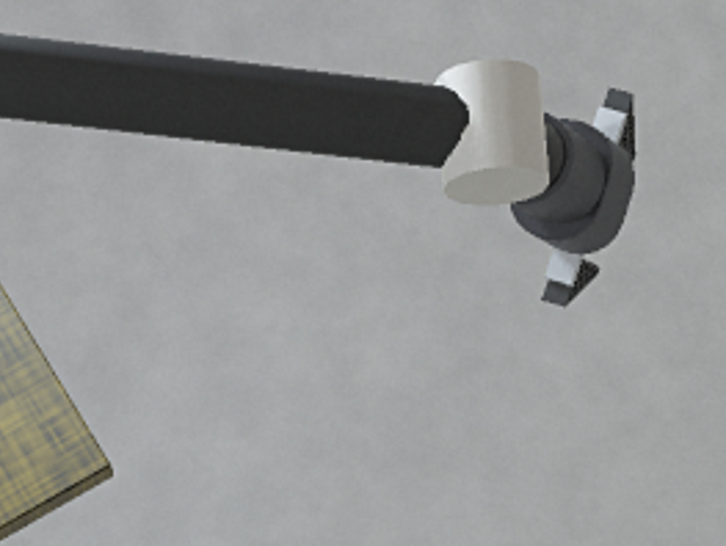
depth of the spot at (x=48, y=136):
338 centimeters.
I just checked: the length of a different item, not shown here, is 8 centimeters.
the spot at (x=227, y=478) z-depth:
326 centimeters.
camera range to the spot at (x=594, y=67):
342 centimeters.
